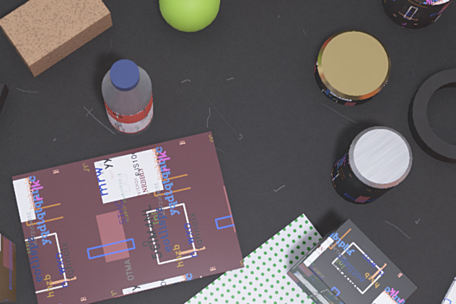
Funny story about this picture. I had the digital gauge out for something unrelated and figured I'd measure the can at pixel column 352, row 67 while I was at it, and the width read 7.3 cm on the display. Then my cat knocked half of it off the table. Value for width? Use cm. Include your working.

Actual size ≈ 7.3 cm (your figure)
There's nothing to calculate: the width is 7.3 cm.
